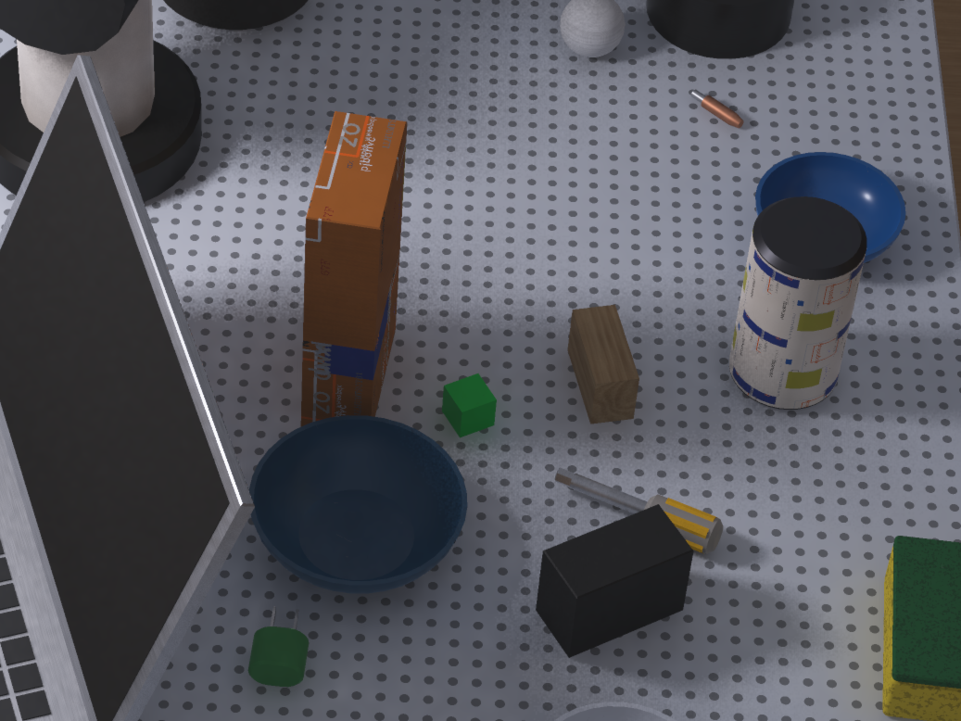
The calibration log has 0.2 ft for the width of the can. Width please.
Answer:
The answer is 0.2 ft.
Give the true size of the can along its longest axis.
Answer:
0.4 ft end to end.
